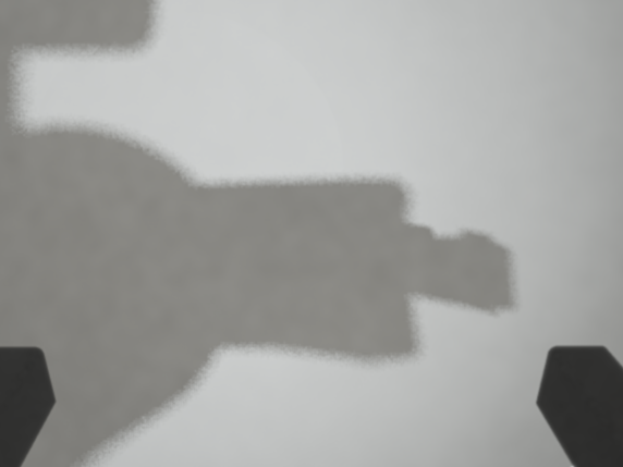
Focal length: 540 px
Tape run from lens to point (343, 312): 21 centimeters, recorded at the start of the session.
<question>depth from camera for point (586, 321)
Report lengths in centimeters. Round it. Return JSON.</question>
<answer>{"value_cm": 17}</answer>
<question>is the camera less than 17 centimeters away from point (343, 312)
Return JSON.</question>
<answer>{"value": false}</answer>
